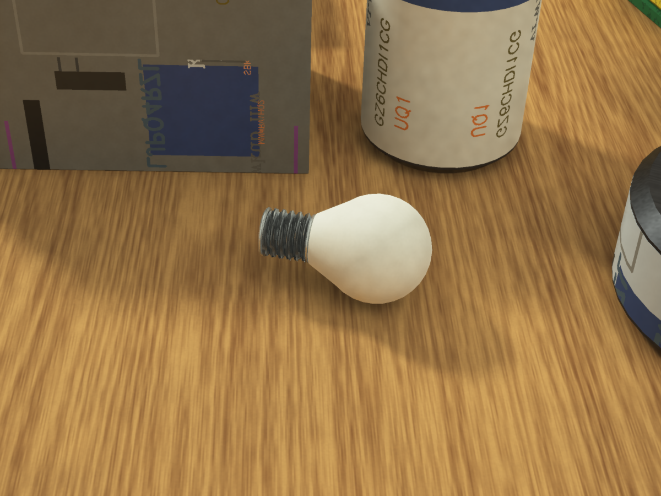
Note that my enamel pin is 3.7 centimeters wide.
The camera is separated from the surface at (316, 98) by 38.9 centimeters.
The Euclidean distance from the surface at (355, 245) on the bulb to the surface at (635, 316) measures 7.7 centimeters.
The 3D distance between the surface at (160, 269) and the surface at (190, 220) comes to 2.4 centimeters.
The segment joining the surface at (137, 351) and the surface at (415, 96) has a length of 11.5 centimeters.
